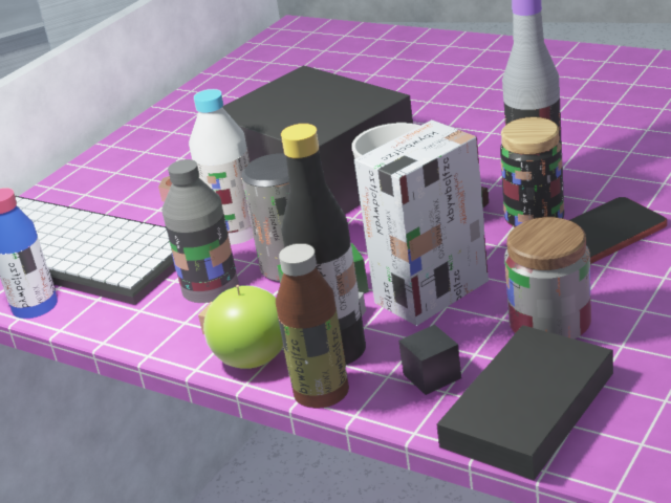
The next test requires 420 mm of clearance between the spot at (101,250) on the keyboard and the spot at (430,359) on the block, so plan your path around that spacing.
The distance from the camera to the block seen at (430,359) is 1033 mm.
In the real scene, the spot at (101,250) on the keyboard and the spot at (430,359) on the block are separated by 453 mm, point to point.
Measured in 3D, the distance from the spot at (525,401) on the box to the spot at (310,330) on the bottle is 190 mm.
